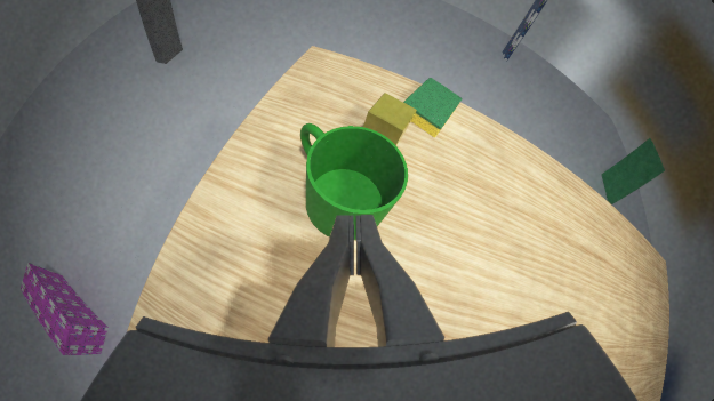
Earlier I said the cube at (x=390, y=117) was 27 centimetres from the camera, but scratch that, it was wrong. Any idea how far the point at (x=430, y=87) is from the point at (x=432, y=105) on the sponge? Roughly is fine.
Around 5 centimetres, point to point.
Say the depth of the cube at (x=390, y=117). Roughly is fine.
Somewhere near 29 centimetres.
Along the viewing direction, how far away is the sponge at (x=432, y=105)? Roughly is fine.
Roughly 35 centimetres.
